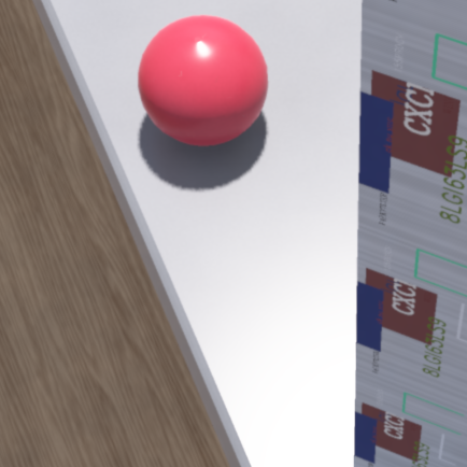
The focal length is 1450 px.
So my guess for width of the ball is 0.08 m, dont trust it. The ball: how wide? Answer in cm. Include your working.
Distance from the camera ≈ 33.9 cm
Edges: (157, 34), (249, 126)
Size in pixels = √((249 - 157)² + (126 - 34)²) = 130 px
Actual size = distance from the camera · size in pixels / focal length = 33.9 · 130 / 1450 = 3.0 cm
